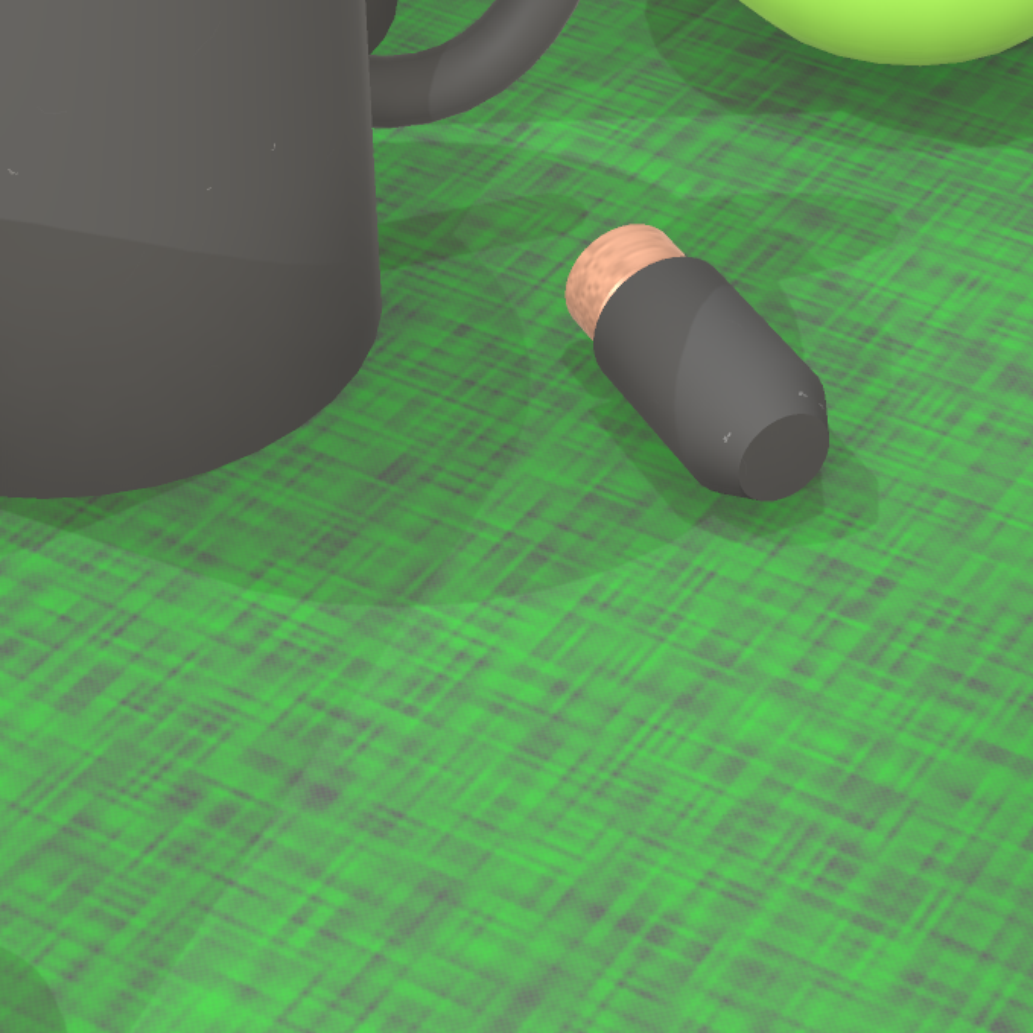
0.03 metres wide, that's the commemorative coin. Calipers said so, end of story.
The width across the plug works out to 0.02 metres.
